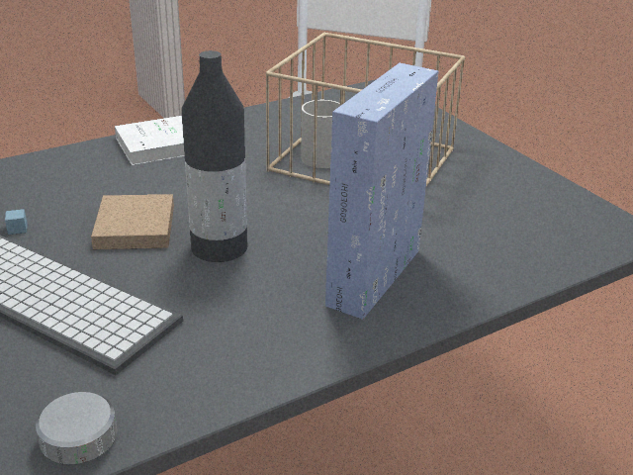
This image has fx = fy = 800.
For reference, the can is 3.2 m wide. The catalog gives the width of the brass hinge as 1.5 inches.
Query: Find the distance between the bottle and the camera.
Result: 44.4 inches
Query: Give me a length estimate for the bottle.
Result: 12.4 inches
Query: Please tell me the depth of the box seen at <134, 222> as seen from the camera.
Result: 49.7 inches
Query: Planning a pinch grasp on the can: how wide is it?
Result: I think there's been a mix-up: it looks like 3.2 inches, not 3.2 m.
